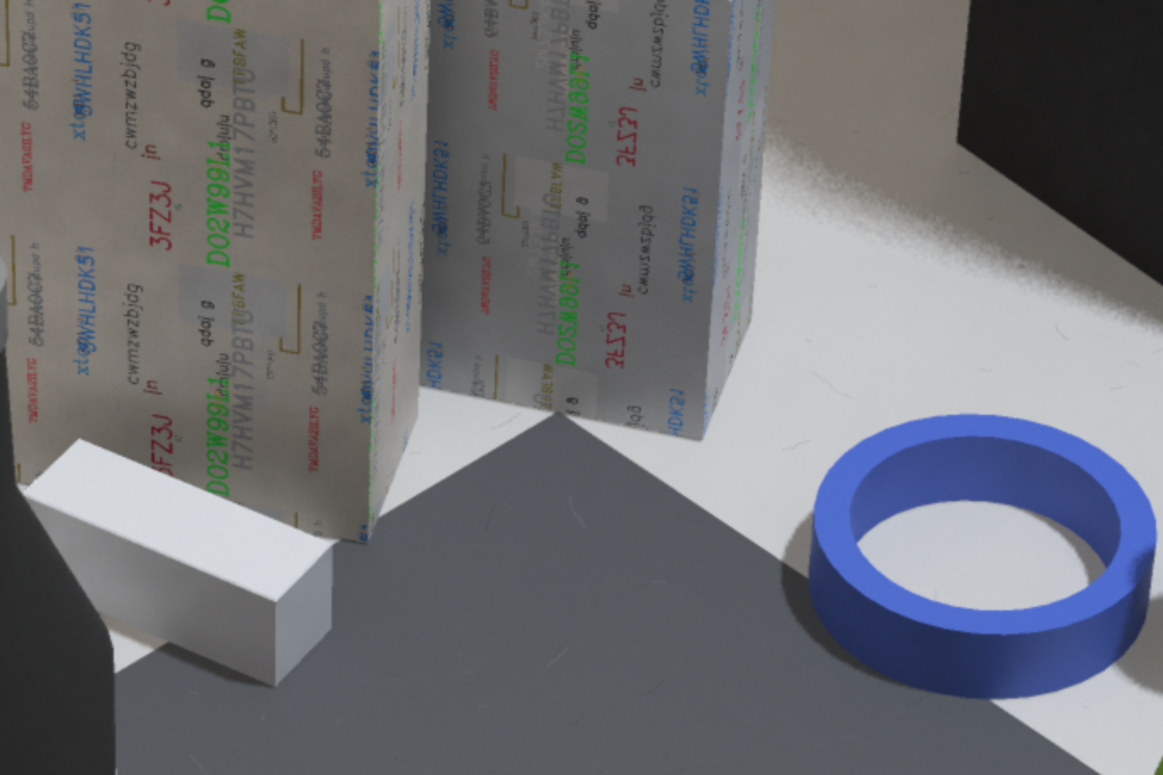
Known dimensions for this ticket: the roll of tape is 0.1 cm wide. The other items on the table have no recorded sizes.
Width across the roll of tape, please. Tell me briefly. 0.1 cm can't be right. It looks like about 0.1 metres.
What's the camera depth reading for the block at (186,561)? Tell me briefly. Depth: 1.76 metres.
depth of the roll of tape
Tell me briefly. About 1.75 metres.
